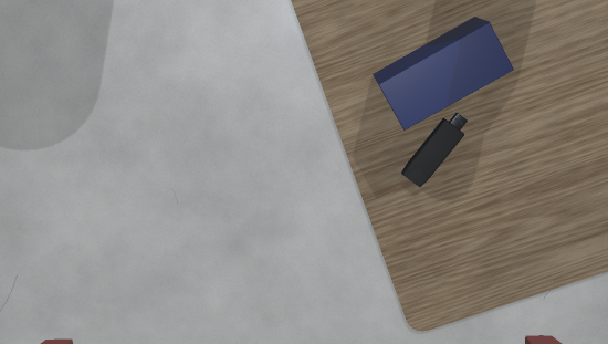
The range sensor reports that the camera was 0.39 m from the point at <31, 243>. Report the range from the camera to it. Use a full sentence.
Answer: In camera coordinates, the point at <31, 243> has a depth of 0.39 m.
